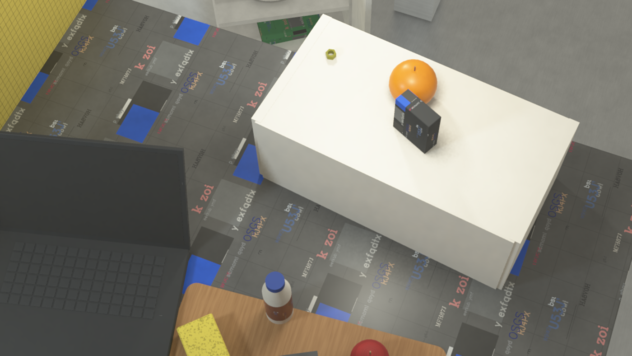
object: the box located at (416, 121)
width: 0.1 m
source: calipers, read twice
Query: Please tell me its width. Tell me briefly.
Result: Width-wise, the box located at (416, 121) comes in at 0.1 m.
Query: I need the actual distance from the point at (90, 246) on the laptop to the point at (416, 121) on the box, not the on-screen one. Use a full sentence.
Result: The point at (90, 246) on the laptop and the point at (416, 121) on the box are 0.7 m apart.
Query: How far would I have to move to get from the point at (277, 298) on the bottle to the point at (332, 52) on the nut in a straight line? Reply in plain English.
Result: Straight-line distance, the point at (277, 298) on the bottle to the point at (332, 52) on the nut: 0.5 m.
